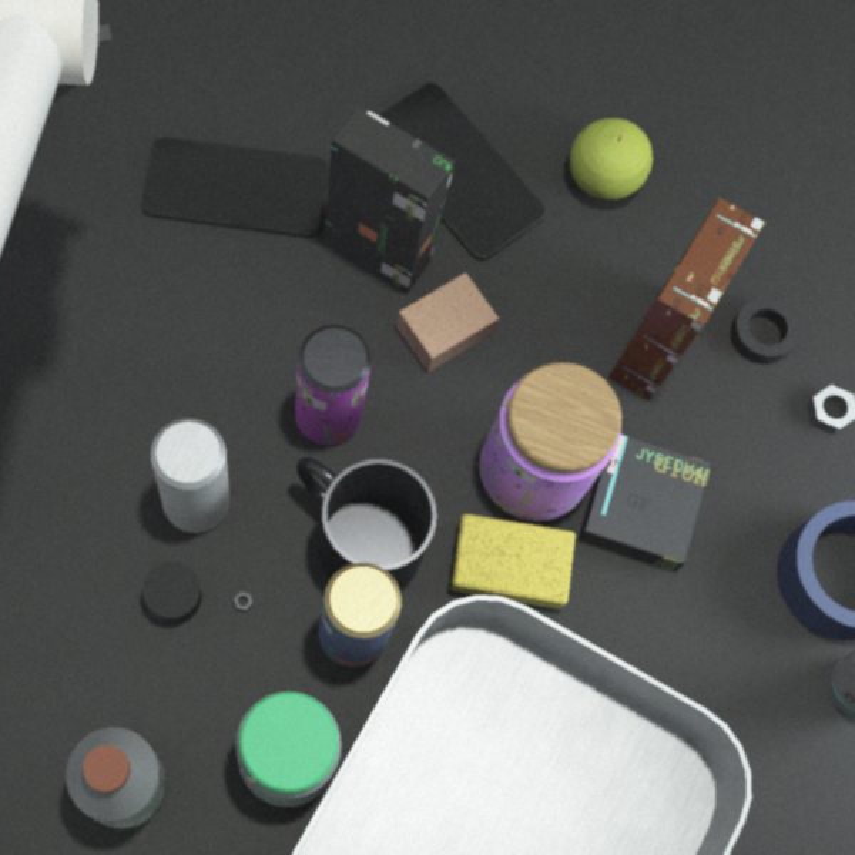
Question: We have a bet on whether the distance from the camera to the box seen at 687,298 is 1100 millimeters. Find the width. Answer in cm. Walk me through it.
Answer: Depth ≈ 107.8 cm
Endpoints: (664, 286), (710, 314)
Apparent size = √((710 − 664)² + (314 − 286)²) = 54 px
Focal length ≈ 1520 px
Physical size = depth × apparent size ÷ focal length = 107.8 × 54 ÷ 1520 = 3.8 cm
